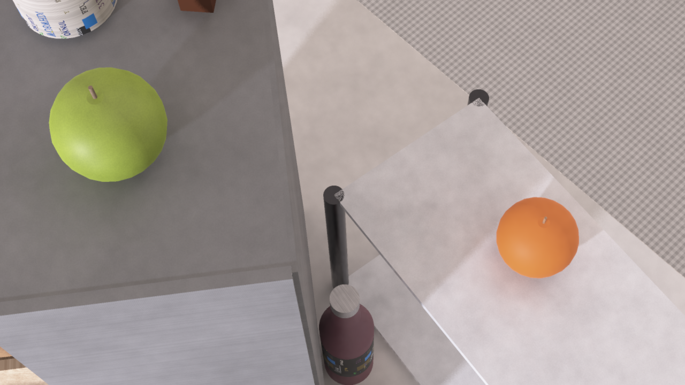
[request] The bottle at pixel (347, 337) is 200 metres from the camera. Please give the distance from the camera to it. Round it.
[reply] About 0.97 metres, going by the photo. Is 200 metres a typo?
